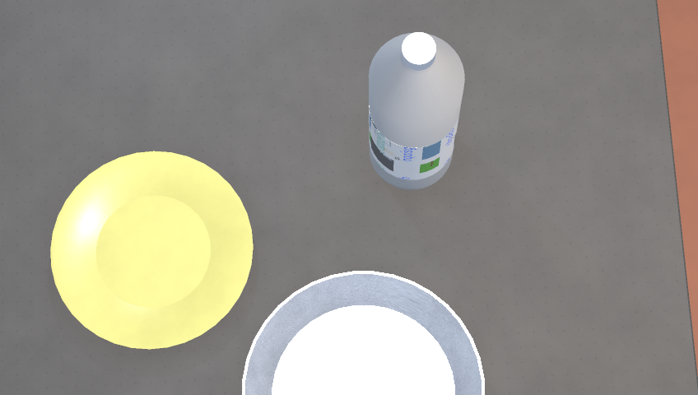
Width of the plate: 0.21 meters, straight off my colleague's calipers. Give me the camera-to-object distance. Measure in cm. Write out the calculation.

True size: about 21.0 cm, as given
Opposite edges: (50, 250), (252, 250)
Size in the image = 252 - 50 = 202 px
Focal length: about 1590 px
Distance from the camera = focal length * true size / size in the image = 1590 * 21.0 / 202 = 165.3 cm
